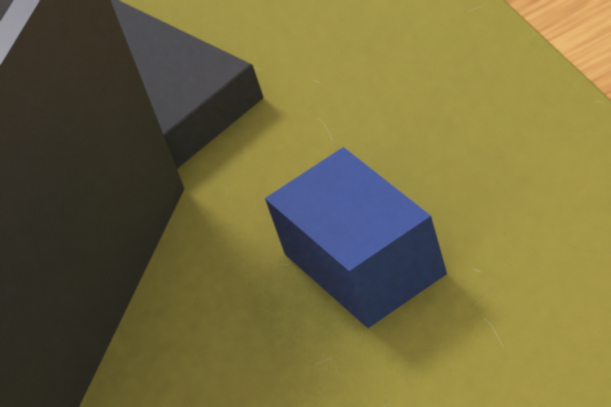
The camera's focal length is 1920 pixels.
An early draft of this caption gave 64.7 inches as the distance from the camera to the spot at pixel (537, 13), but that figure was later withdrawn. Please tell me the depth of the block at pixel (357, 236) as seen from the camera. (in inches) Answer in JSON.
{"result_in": 35.3}
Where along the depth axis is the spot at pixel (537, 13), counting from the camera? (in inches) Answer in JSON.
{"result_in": 89.7}
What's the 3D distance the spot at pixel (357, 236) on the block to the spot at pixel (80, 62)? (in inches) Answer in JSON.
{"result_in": 6.1}
